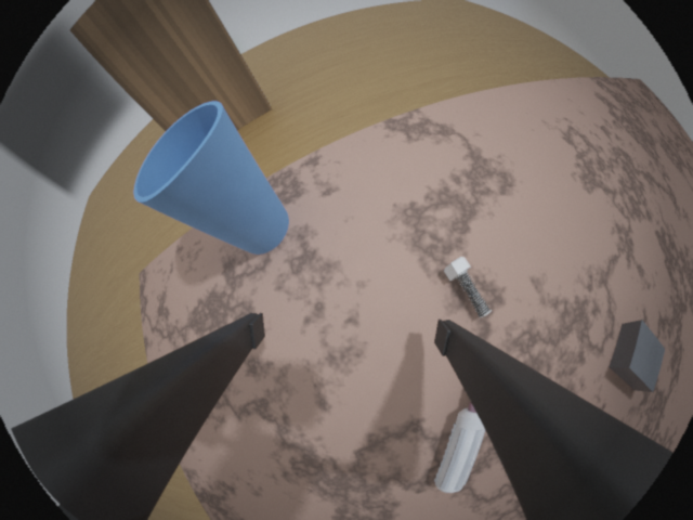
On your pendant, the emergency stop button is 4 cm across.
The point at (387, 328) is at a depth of 15.1 cm.
